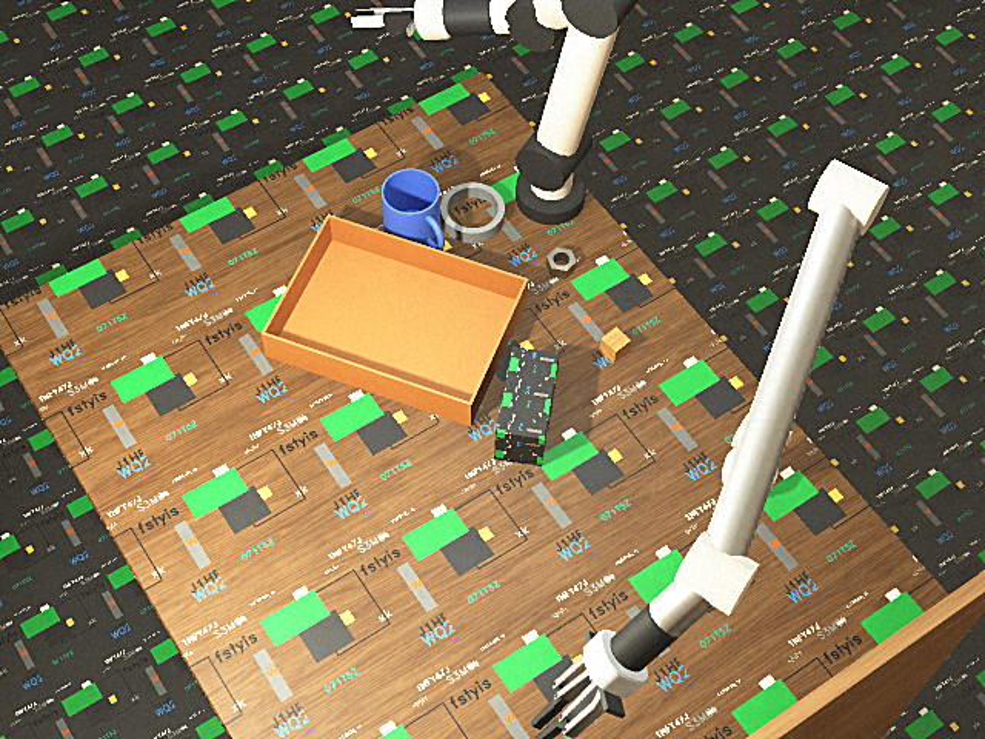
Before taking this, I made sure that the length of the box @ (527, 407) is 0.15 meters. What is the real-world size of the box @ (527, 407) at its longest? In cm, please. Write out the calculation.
True size = 15.0 cm (your figure)
There's nothing to calculate: the length is 15.0 cm.
